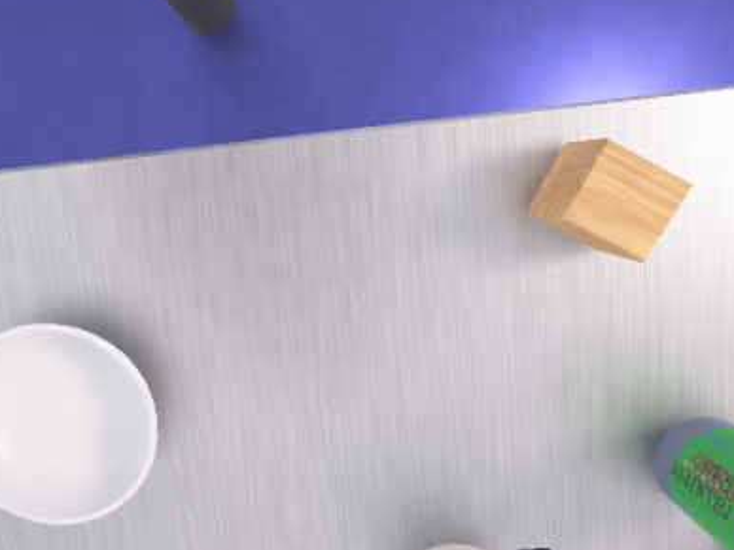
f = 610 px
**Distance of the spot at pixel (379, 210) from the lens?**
About 302 mm

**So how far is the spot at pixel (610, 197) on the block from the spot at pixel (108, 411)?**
About 257 mm

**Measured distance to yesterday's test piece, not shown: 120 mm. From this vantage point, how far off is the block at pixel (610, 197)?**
About 268 mm

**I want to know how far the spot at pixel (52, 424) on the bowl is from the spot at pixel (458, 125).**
About 255 mm

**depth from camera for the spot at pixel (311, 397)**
About 314 mm

